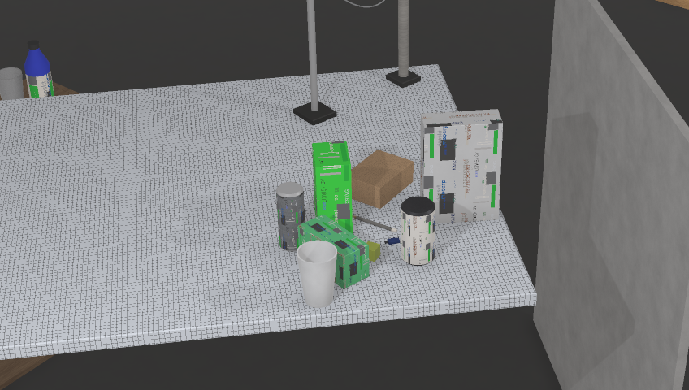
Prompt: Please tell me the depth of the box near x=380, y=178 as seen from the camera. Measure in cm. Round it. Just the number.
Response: 270

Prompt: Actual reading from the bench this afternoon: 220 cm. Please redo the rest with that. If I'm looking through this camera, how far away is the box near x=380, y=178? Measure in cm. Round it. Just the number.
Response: 220

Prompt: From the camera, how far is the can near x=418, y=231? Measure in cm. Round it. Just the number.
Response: 202

